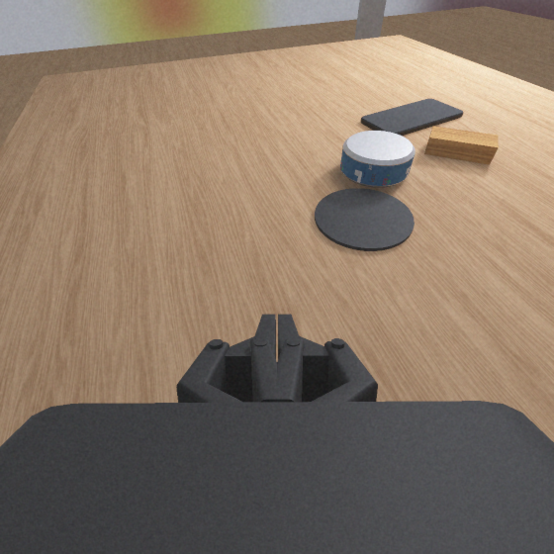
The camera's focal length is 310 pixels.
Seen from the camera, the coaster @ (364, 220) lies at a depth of 332 mm.
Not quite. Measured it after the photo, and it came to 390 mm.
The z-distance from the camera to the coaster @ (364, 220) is 390 mm.
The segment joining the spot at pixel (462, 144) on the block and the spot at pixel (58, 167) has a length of 634 mm.
